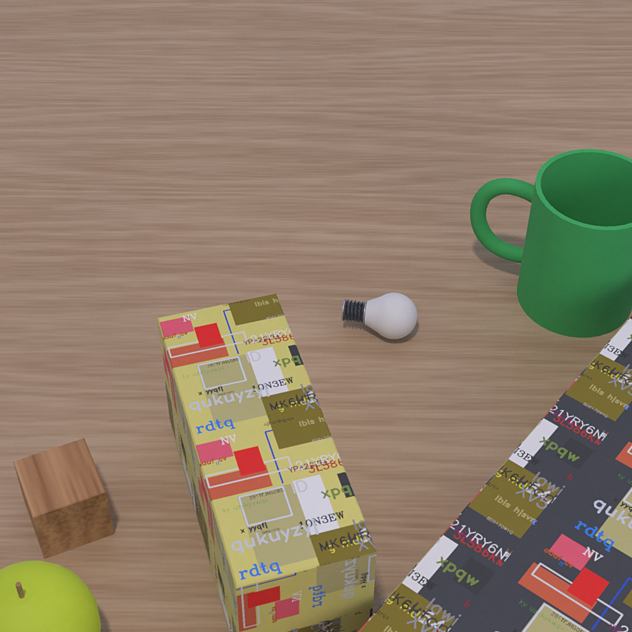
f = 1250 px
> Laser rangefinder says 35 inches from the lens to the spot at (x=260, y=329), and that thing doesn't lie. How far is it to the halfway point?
17.5 inches
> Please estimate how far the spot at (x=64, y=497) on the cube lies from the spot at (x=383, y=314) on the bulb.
12 inches
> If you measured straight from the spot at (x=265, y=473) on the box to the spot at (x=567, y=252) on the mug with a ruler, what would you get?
13.2 inches
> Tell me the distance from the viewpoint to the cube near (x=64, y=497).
34.3 inches
